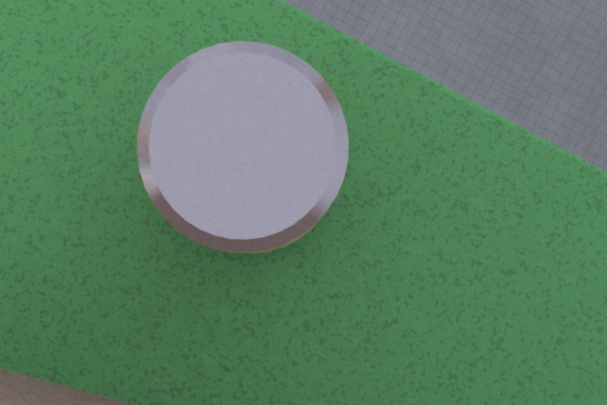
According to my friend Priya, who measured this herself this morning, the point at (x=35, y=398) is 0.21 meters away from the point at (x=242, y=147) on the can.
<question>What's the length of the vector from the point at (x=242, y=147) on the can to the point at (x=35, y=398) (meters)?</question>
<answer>0.21 meters</answer>
